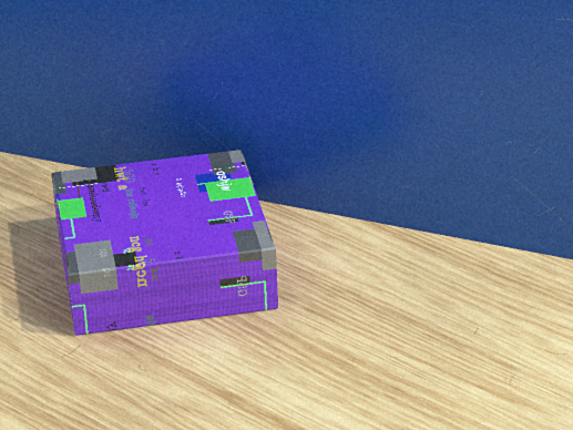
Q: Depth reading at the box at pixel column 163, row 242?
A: 82.5cm.
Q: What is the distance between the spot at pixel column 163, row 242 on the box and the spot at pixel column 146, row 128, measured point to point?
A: 11cm.
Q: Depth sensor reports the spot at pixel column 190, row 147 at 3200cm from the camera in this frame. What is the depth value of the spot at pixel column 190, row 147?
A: About 91.6cm, going by the photo. Is 3200cm a typo?
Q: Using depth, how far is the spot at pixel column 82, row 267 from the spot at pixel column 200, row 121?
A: 12.6cm.
